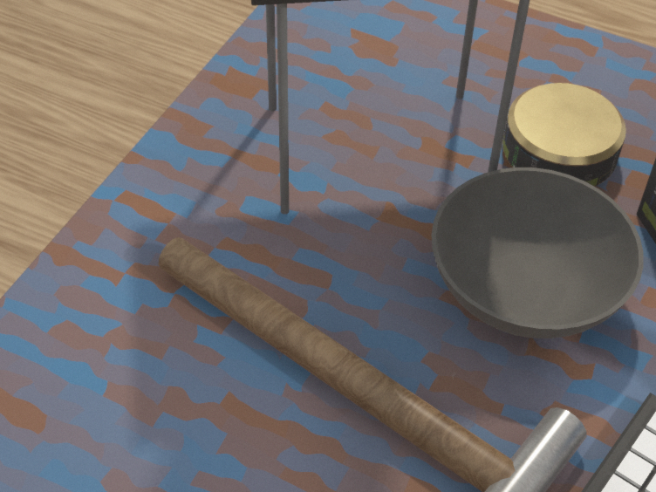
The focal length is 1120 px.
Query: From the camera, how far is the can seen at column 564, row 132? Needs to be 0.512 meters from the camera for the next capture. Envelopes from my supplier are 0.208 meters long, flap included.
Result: 0.799 meters.
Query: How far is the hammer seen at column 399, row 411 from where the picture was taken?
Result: 0.662 meters.
